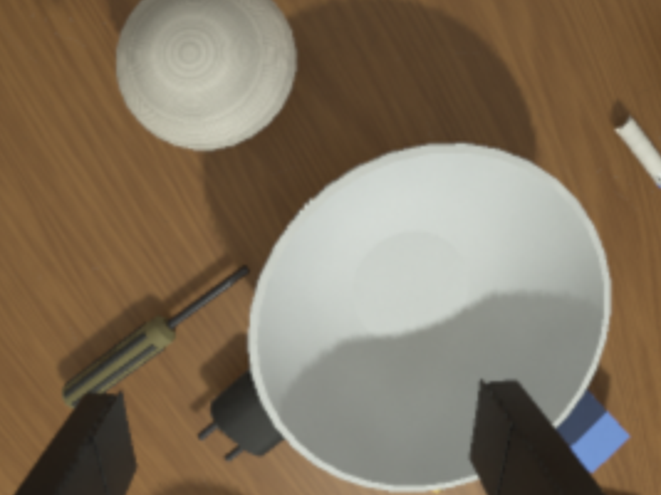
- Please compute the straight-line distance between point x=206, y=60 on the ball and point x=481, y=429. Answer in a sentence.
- The Euclidean distance from point x=206, y=60 on the ball to point x=481, y=429 measures 13 cm.
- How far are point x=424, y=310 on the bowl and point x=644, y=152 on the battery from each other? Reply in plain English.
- Straight-line distance, point x=424, y=310 on the bowl to point x=644, y=152 on the battery: 14 cm.
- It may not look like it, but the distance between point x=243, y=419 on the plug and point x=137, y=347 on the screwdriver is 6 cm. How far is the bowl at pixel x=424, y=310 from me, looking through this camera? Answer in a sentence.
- The depth of the bowl at pixel x=424, y=310 is 25 cm.
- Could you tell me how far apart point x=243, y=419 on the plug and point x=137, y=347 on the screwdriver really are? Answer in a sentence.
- Measured point to point, point x=243, y=419 on the plug and point x=137, y=347 on the screwdriver are 6 cm apart.
